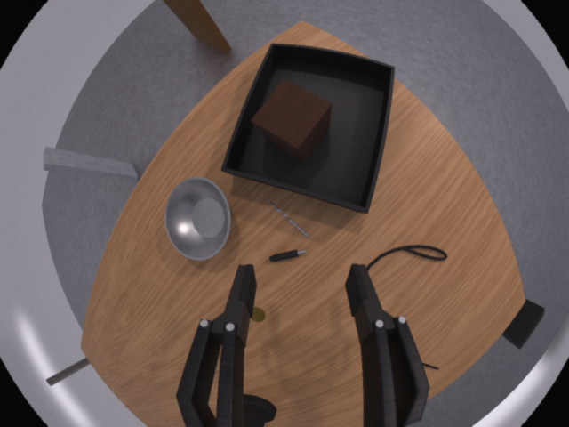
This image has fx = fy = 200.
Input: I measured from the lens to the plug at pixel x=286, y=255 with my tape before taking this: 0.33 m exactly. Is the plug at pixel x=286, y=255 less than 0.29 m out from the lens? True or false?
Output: false
